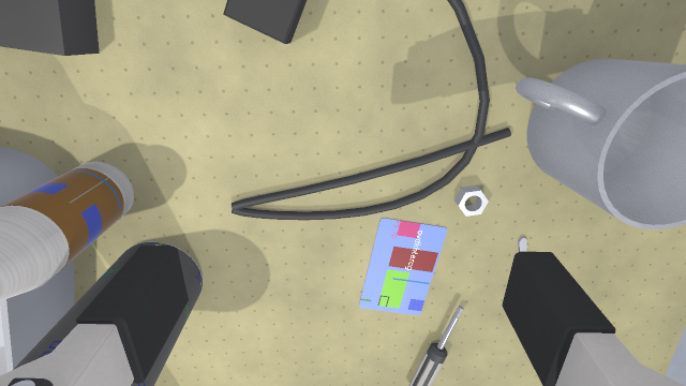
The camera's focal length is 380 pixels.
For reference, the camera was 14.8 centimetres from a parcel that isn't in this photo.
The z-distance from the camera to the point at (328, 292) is 31.5 centimetres.
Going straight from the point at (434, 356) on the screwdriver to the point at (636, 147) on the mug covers 22.4 centimetres.
